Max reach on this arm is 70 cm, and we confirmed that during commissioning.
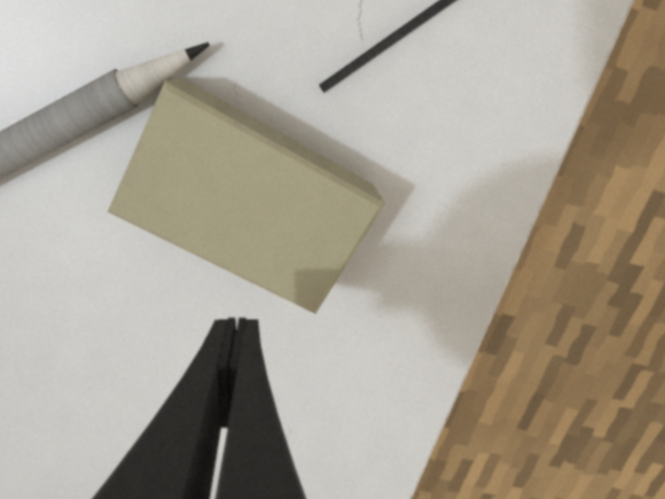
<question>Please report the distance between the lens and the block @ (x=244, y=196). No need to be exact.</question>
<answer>I'd estimate 15 cm.</answer>
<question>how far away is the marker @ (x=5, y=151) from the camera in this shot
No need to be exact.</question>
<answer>Close to 15 cm.</answer>
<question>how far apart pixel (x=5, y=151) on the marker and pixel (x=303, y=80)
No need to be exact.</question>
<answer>It comes to 9 cm.</answer>
